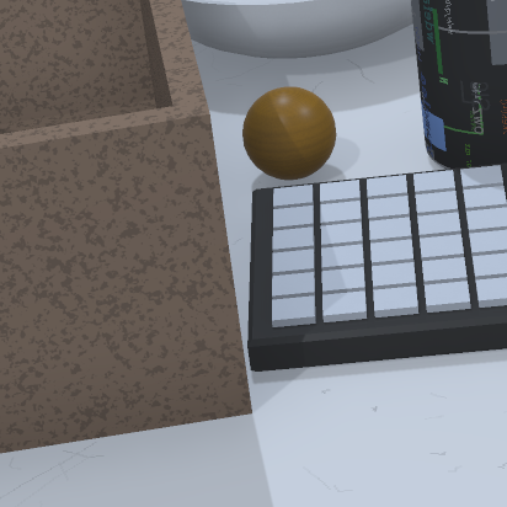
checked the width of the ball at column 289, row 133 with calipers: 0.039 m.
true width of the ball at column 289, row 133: 0.039 m
